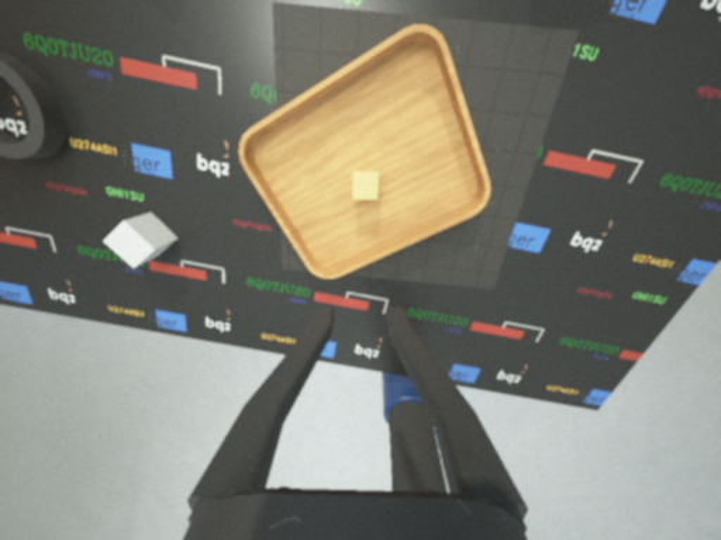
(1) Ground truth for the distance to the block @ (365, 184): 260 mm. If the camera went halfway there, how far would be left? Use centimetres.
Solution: 13 centimeters
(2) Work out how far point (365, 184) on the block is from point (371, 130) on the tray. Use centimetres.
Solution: 5.4 centimeters
